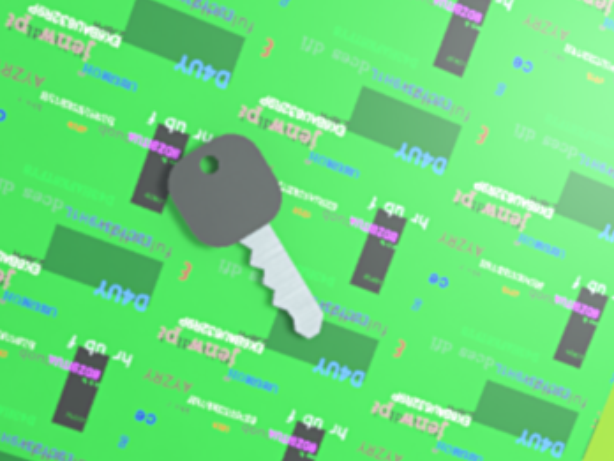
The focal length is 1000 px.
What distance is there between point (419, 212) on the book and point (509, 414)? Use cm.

5.2

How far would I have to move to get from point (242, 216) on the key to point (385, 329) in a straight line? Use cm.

4.1

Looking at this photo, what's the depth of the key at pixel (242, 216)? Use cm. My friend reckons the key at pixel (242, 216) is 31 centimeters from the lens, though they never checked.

21.5

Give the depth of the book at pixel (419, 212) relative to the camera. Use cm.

22.2

